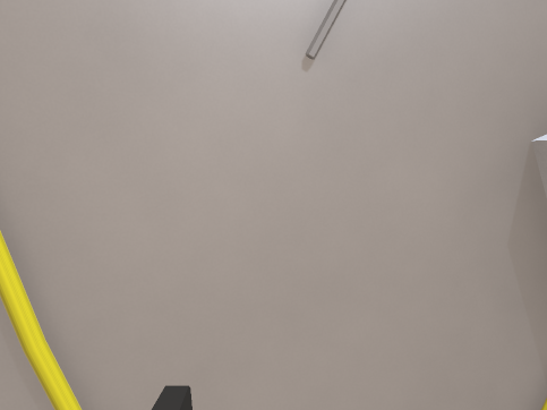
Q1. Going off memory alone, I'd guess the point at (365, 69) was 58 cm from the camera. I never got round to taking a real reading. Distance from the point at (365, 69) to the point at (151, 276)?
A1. 10 cm

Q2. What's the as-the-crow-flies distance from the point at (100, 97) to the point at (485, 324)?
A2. 16.1 cm

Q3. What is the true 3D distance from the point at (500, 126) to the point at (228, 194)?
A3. 10.5 cm

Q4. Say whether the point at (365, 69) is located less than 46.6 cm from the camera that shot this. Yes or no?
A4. yes

